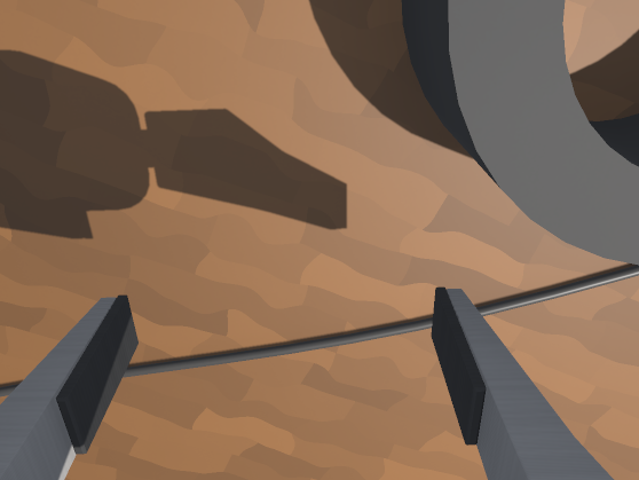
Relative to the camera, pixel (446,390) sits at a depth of 0.19 m.
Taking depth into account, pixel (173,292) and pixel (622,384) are 0.17 m apart.
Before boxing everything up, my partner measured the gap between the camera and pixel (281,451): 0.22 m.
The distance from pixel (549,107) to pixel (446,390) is 0.14 m.
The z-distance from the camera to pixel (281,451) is 0.22 m.
